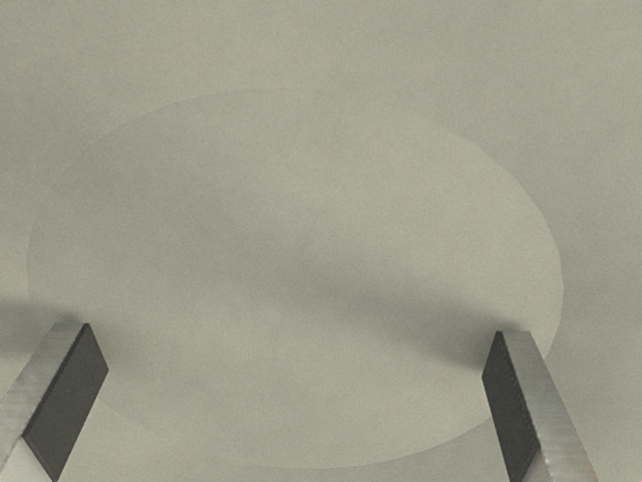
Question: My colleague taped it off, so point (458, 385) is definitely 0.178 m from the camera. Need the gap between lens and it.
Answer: 0.178 m

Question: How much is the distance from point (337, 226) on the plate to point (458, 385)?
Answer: About 0.084 m

